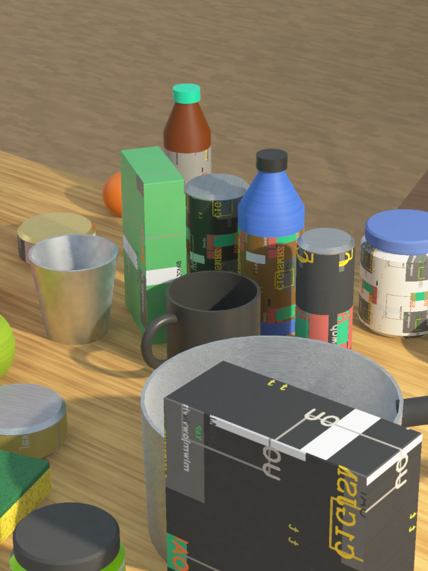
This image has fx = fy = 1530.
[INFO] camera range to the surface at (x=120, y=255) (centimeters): 167.7
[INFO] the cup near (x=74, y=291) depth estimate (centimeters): 145.4
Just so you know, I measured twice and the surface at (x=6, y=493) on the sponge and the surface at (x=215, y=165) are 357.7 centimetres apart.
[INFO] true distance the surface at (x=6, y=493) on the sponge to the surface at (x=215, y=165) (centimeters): 357.7
